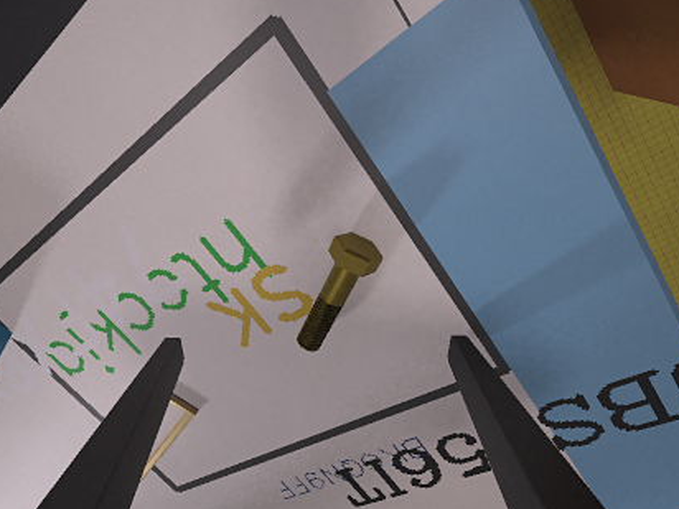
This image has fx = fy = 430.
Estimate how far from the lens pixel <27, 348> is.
6.3 inches.
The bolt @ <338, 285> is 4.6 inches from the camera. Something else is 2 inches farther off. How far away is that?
6.6 inches.
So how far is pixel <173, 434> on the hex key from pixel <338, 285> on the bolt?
4 inches.
